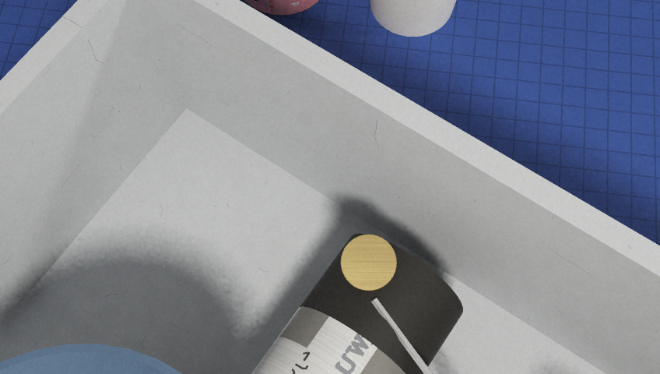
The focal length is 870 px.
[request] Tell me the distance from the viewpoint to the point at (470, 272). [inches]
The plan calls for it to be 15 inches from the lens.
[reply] 15.7 inches
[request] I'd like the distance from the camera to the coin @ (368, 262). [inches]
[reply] 13.9 inches
